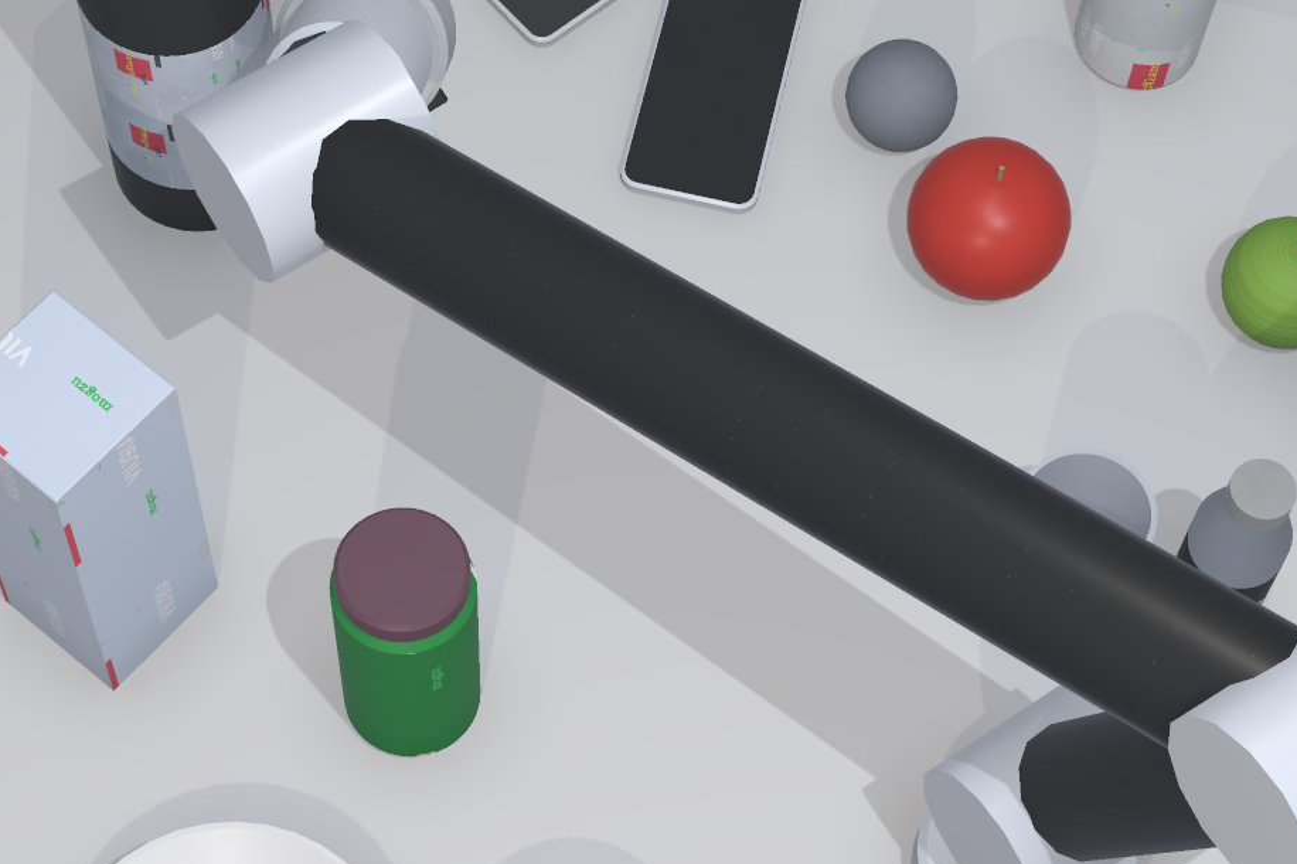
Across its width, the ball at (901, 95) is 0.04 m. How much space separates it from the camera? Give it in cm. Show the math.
Physical size ≈ 4.0 cm (your figure)
Endpoints: (846, 96), (956, 96)
Apparent size = 956 - 846 = 110 px
Focal length ≈ 3150 px
Distance from the camera = focal length · physical size / apparent size = 3150 · 4.0 / 110 = 114.5 cm
